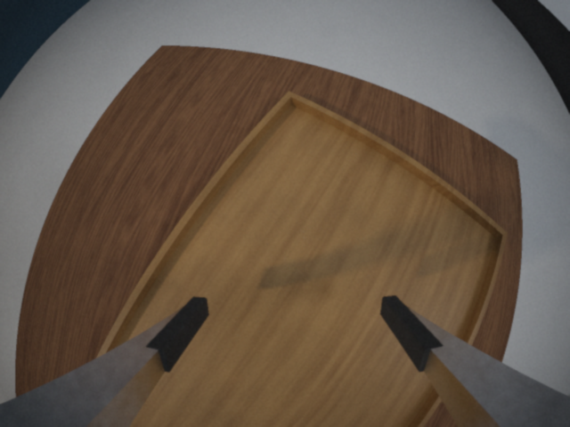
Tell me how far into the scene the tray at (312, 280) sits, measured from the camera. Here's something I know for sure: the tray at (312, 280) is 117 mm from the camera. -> Seen from the camera, the tray at (312, 280) lies at a depth of 117 mm.
